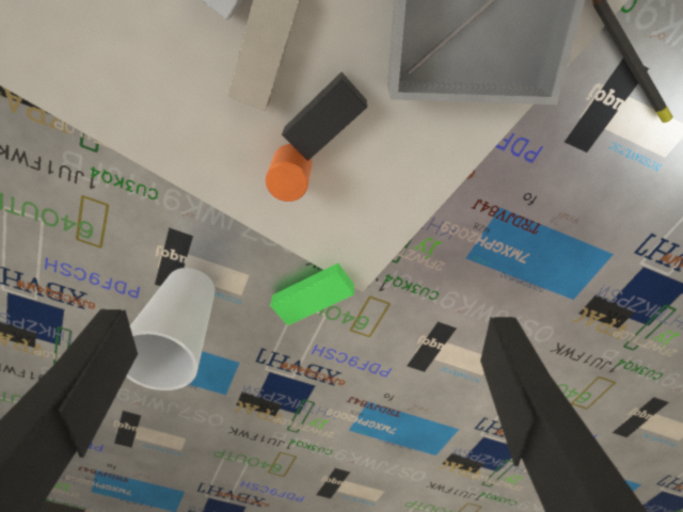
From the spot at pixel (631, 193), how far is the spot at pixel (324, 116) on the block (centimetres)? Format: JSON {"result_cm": 26}
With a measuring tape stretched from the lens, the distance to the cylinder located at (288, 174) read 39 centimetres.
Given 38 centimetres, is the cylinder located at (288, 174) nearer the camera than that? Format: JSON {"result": false}
